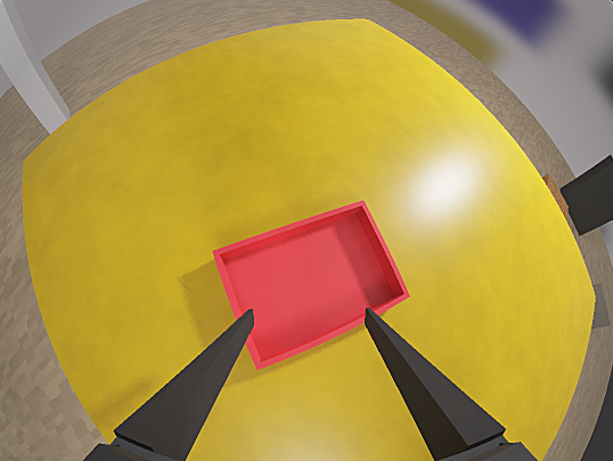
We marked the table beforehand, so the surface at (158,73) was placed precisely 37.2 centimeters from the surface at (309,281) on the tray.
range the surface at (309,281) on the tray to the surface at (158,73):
37.2 centimeters.
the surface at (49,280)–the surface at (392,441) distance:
38.2 centimeters.
